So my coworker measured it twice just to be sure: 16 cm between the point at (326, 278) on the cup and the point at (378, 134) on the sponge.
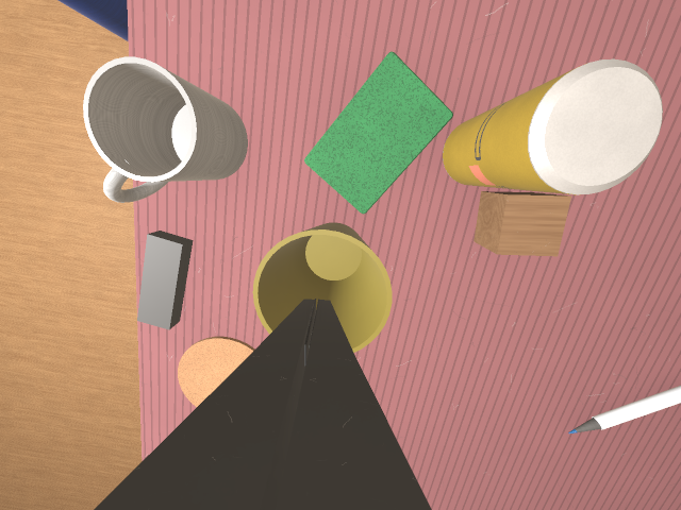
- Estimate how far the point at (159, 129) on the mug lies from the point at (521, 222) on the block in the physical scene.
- roughly 34.4 cm
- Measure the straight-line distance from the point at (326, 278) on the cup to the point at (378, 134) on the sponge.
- 16 cm
